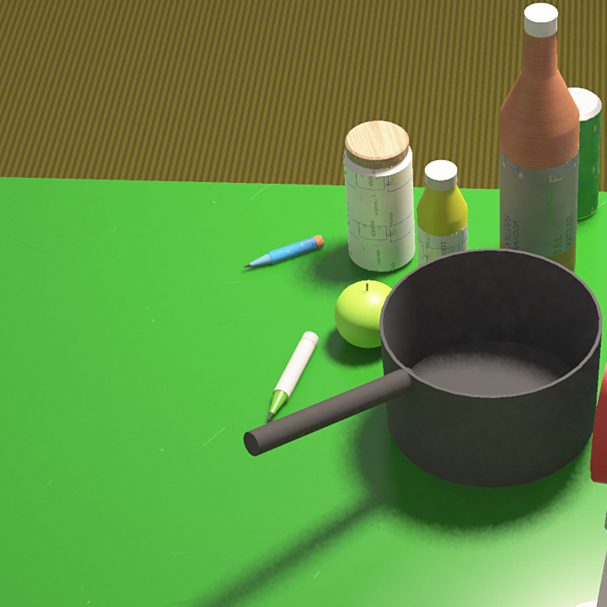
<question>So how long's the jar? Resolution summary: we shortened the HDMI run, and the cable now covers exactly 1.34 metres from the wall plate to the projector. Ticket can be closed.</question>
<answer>It measures roughly 0.15 metres.</answer>
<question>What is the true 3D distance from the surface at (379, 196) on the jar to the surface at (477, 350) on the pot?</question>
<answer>About 0.18 metres, straight-line.</answer>
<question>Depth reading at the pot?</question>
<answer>Roughly 2.16 metres from the viewpoint.</answer>
